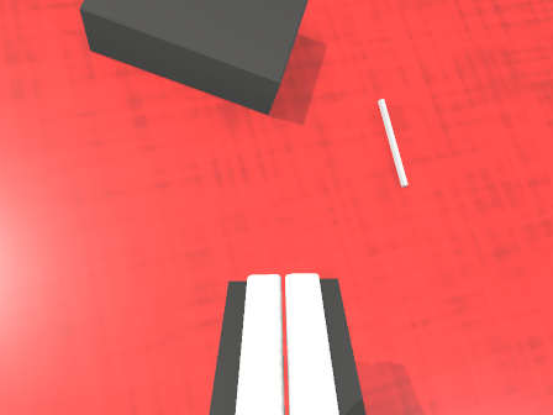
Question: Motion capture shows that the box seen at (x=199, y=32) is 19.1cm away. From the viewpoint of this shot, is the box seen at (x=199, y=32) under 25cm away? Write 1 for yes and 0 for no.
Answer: 1

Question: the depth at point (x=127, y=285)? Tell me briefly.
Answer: 18.5cm from the camera.

